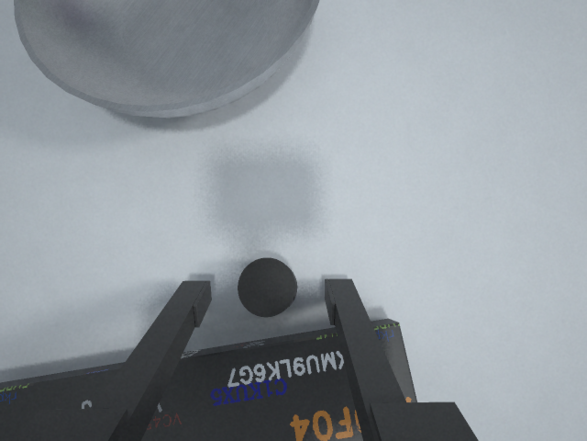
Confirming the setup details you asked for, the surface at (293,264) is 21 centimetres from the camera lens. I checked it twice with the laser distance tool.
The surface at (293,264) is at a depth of 21 centimetres.
